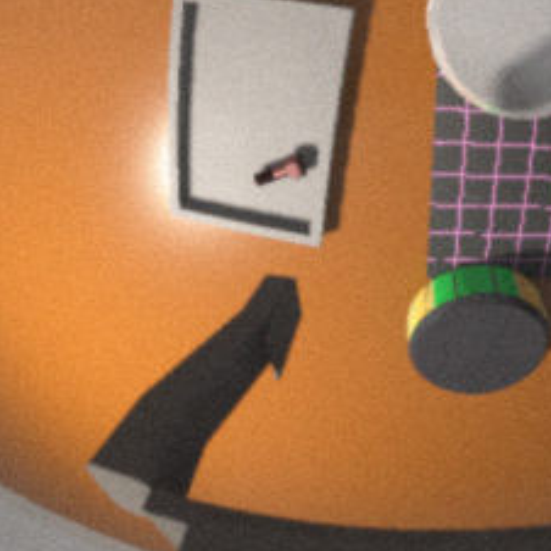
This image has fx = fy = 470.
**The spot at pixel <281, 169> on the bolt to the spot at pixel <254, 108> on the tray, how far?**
35 mm.

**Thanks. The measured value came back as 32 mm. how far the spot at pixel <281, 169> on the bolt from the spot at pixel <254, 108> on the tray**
32 mm.

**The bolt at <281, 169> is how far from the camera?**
222 mm.

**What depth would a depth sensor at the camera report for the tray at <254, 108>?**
217 mm.

